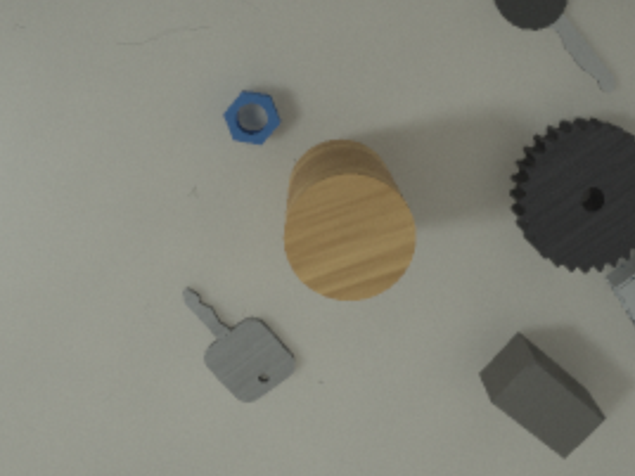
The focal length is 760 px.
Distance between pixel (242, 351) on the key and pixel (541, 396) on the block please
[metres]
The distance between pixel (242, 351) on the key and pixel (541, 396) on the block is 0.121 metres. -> 0.121
